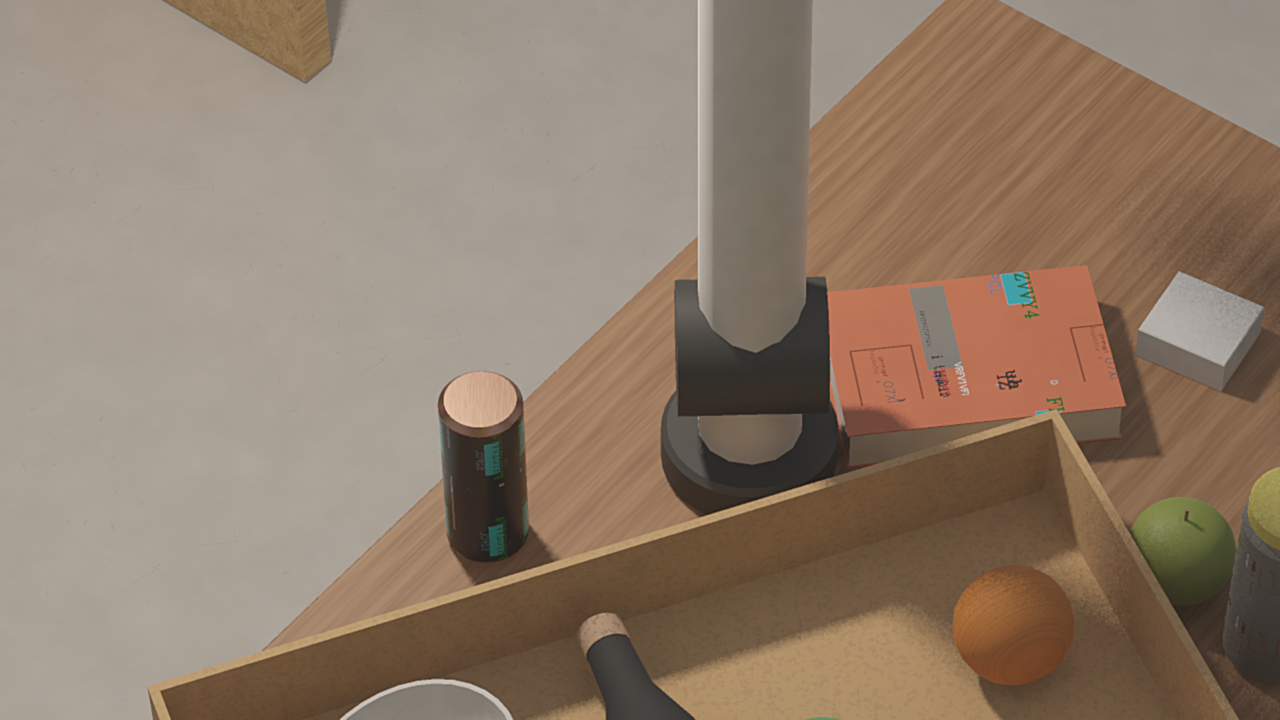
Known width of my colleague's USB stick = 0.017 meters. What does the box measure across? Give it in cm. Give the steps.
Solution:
Distance ≈ 273.2 cm
Edges: (1152, 310), (1247, 351)
Span in pixels = √((1247 - 1152)² + (351 - 310)²) = 103 px
Focal length ≈ 4130 px
True span = distance × span in pixels / focal length = 273.2 × 103 / 4130 = 6.8 cm
